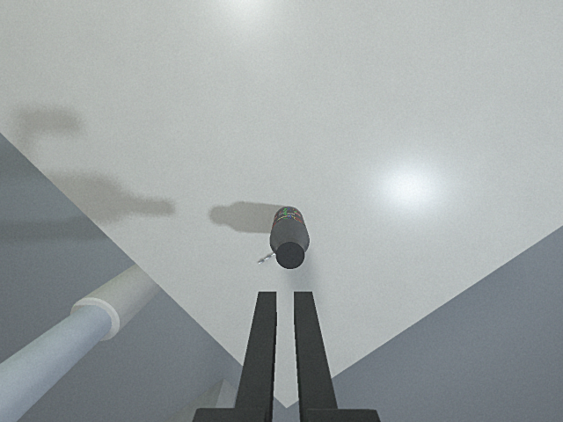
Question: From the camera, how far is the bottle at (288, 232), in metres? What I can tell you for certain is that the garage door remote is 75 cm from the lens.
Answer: 0.249 metres

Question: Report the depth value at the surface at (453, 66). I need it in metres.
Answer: 0.322 metres

